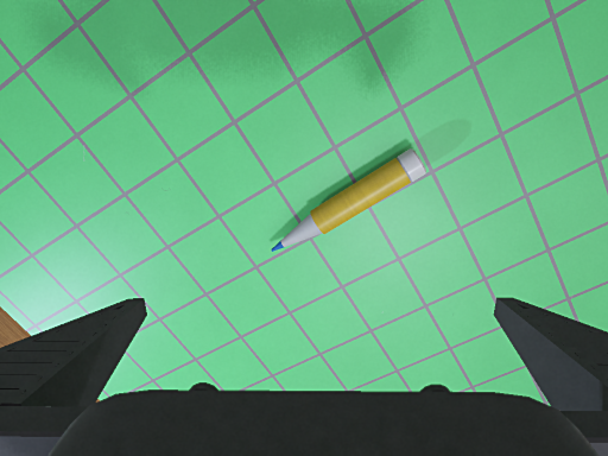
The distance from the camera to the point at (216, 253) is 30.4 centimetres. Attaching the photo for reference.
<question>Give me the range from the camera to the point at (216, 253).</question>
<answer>The answer is 30.4 centimetres.</answer>
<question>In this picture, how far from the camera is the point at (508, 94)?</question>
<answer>The depth is 25 centimetres.</answer>
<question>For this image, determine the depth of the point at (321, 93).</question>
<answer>The depth is 25.4 centimetres.</answer>
